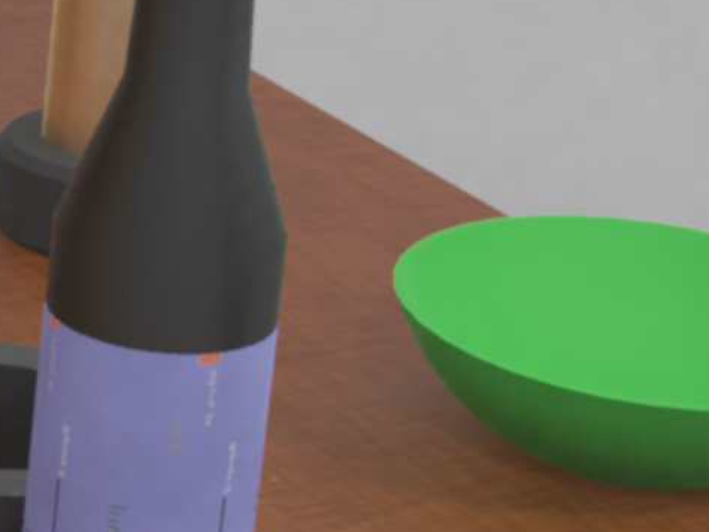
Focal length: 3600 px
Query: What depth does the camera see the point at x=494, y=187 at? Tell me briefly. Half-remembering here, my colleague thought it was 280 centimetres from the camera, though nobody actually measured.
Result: 382.3 centimetres from the camera.
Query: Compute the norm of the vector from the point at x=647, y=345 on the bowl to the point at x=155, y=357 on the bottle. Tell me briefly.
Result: About 36.3 centimetres, straight-line.
